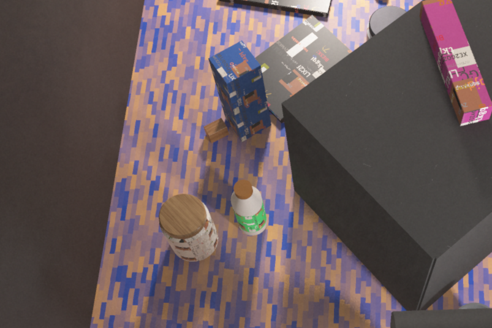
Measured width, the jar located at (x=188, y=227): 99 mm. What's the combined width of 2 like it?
198 mm.
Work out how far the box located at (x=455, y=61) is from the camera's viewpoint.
1319 mm.
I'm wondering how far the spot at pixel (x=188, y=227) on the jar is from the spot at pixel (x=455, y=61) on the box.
612 mm.
